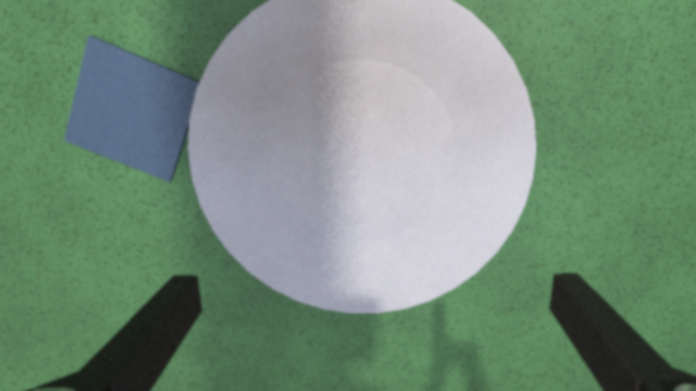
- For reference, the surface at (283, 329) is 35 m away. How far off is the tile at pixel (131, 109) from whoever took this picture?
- Approx. 29.8 cm.
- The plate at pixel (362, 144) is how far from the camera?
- Approx. 29.8 cm.
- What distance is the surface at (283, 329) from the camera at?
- It looks closer to 34.9 cm, so I'd double-check that 35 m.
